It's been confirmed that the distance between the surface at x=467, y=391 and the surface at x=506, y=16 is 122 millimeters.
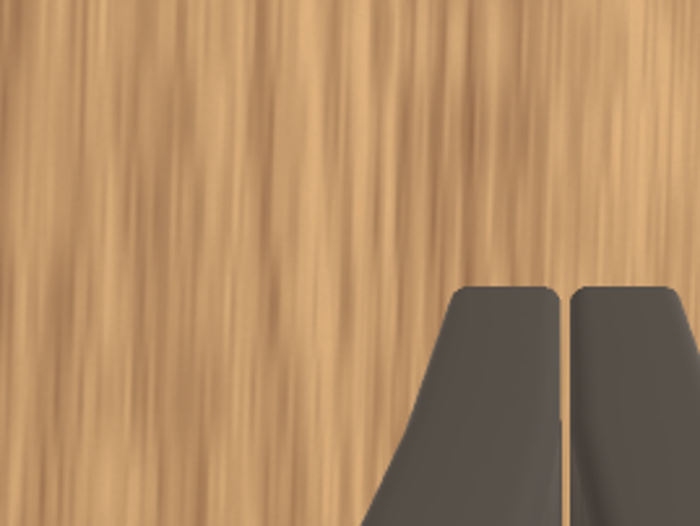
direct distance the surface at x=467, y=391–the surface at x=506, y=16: 122 millimeters
